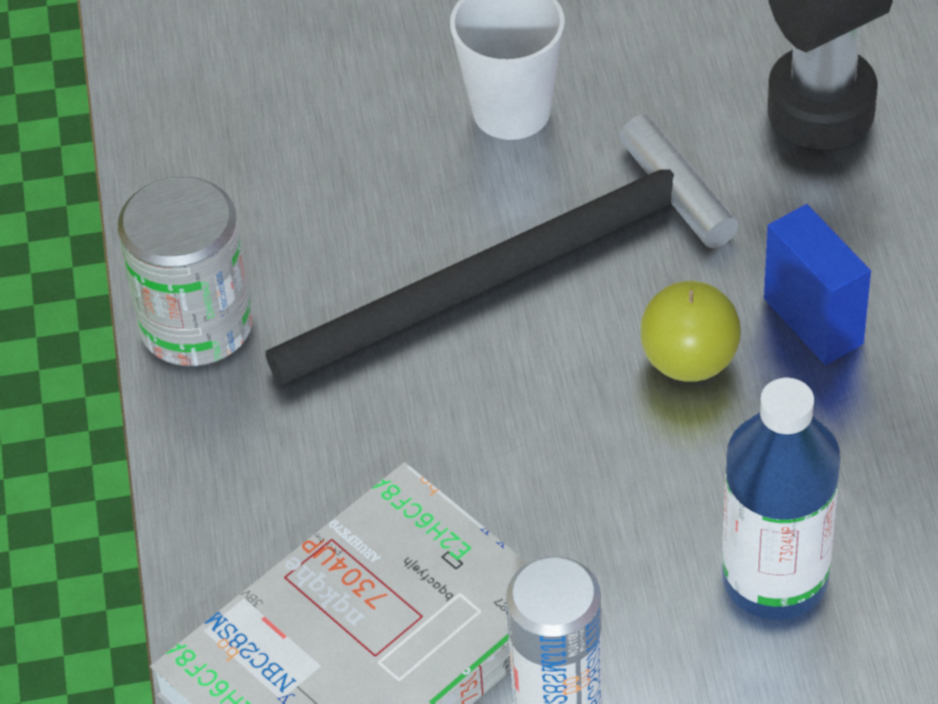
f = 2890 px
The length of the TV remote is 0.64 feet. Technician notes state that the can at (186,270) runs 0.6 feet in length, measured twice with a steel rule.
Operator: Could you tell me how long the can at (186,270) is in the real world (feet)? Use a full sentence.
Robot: The overall length of the can at (186,270) works out to 0.6 feet.
